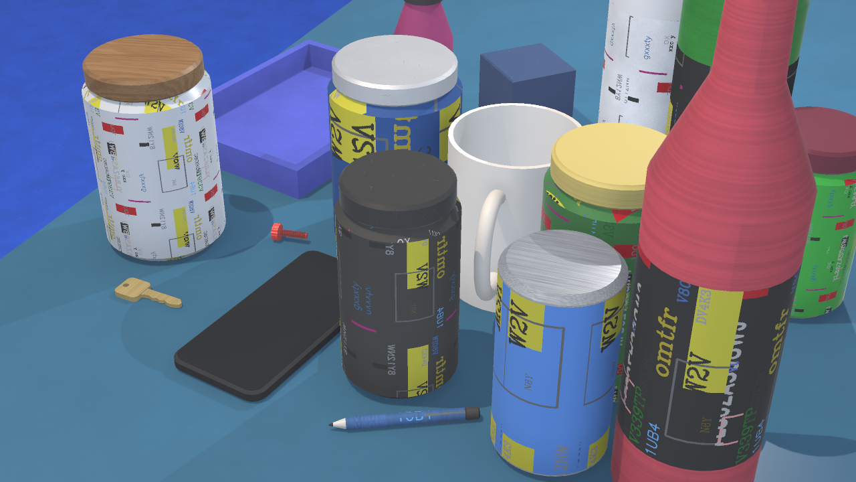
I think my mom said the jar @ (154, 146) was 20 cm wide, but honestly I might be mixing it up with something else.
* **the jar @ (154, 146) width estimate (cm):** 8.1
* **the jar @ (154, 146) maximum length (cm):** 15.2
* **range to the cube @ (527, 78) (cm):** 91.6
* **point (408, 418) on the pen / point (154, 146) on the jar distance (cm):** 24.6
